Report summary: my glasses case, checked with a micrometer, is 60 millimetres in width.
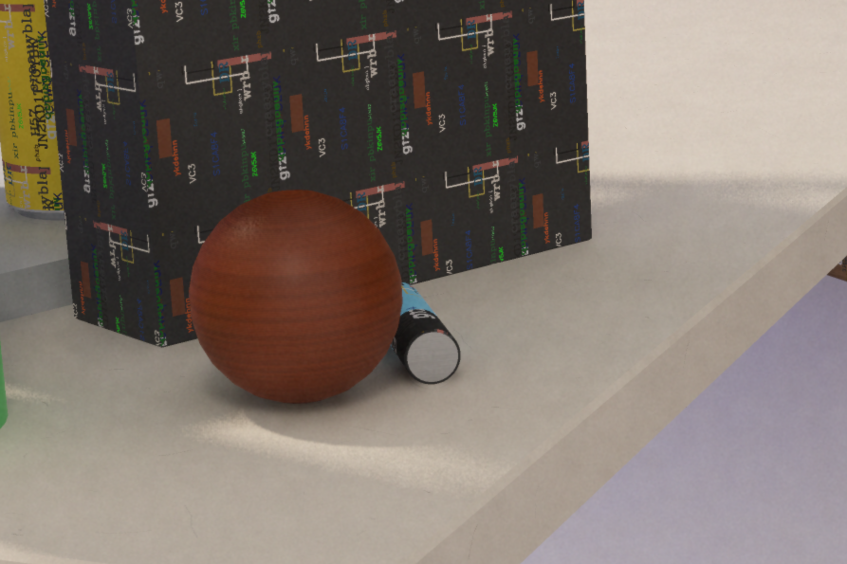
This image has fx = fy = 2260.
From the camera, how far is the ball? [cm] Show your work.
Physical span ≈ 6.6 cm
Endpoints: (220, 221), (371, 372)
Apparent span = sqrt((371 - 220)^2 + (372 - 221)^2) = 214 px
Depth = focal length * physical span / apparent span = 2260 * 6.6 / 214 = 69.7 cm
